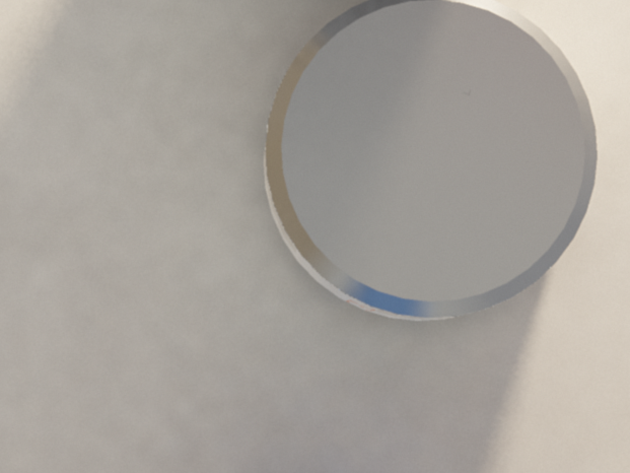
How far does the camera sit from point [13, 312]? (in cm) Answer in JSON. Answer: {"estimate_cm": 46}
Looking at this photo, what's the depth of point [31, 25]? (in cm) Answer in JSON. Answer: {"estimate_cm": 46.6}
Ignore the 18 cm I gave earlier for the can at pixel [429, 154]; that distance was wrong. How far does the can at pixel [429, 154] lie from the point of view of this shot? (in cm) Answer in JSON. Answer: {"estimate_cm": 43.3}
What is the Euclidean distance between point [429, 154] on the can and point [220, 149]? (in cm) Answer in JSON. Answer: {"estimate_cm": 6.4}
